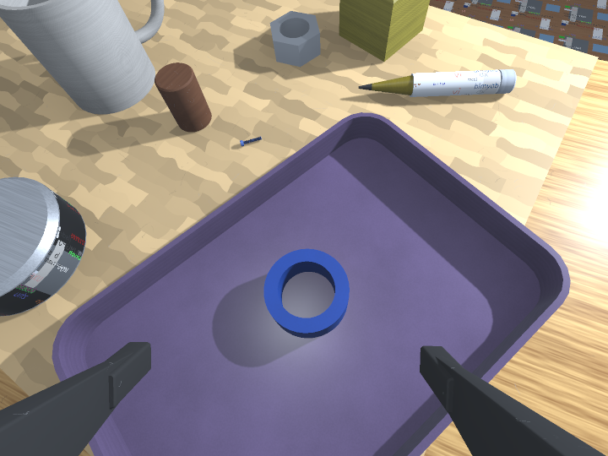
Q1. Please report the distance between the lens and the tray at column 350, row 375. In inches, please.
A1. approx. 7.6 in

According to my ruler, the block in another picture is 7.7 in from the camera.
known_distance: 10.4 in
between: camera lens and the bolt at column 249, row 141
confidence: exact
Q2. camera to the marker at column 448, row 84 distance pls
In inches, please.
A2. approx. 10.2 in

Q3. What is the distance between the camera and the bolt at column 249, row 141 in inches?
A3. 10.4 in

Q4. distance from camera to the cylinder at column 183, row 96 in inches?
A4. approx. 9.6 in

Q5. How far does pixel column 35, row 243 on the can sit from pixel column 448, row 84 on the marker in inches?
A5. approx. 11.4 in

